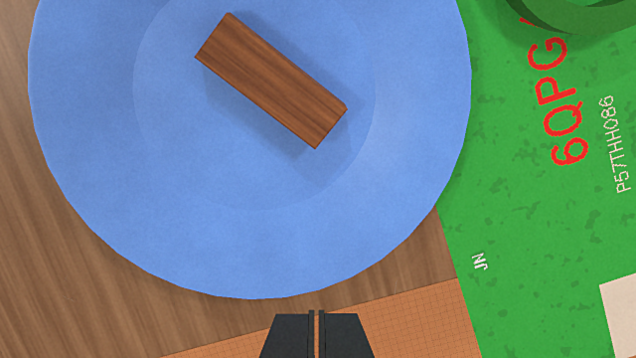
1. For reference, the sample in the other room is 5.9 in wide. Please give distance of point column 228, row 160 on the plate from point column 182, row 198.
1.4 in
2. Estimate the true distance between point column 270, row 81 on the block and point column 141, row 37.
3.1 in
